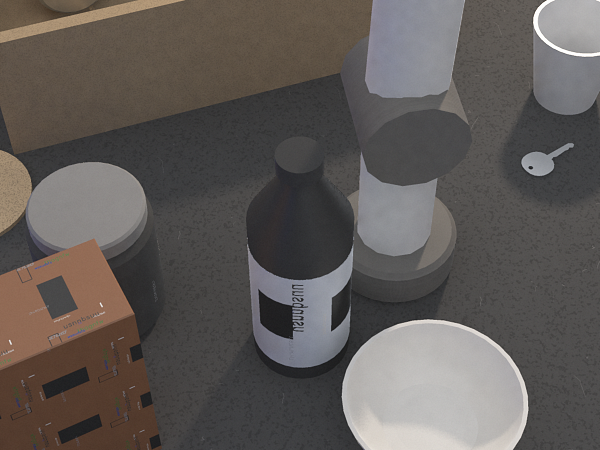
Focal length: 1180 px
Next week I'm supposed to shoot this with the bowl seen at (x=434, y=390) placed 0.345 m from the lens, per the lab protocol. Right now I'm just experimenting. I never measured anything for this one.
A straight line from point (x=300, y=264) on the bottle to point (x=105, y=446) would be 0.178 m long.
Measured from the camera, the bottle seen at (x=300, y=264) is 0.736 m away.
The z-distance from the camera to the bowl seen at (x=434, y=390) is 0.829 m.
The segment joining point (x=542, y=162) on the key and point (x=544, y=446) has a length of 0.26 m.
